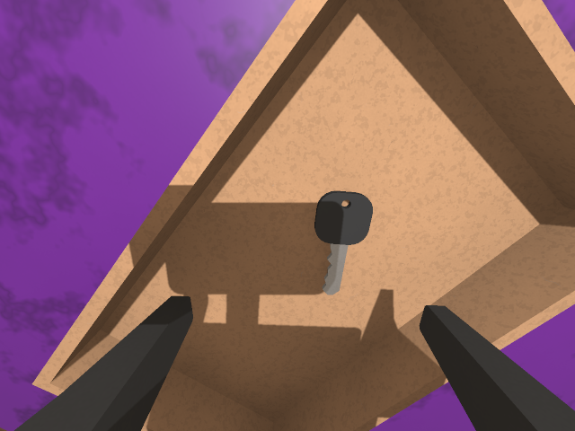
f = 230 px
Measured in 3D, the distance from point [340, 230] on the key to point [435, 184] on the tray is 4cm.
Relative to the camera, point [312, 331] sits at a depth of 13cm.
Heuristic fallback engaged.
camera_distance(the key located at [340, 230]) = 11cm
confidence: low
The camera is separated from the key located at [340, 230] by 10cm.
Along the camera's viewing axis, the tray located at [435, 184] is 10cm out.
